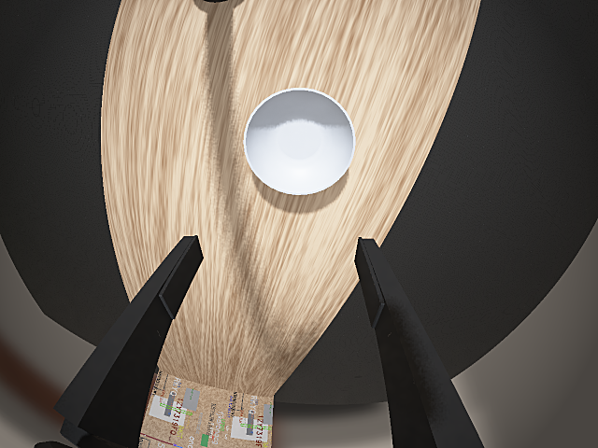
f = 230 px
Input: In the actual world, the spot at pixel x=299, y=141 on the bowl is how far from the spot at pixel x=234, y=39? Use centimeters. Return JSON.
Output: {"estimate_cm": 18.4}
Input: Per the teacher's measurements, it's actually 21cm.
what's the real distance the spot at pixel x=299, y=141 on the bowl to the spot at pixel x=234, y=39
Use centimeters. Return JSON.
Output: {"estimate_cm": 21}
